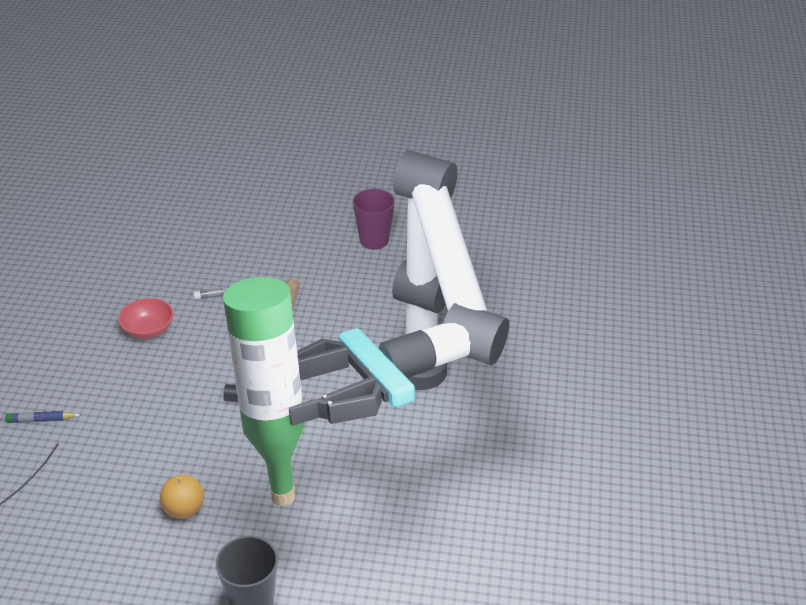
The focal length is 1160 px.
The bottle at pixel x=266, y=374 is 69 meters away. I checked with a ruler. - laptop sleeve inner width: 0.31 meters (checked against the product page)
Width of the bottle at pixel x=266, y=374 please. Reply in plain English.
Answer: 0.07 meters or so.
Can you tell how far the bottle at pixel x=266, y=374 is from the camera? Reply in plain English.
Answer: Roughly 1.33 meters. The 69 meters figure must have the wrong number or unit.
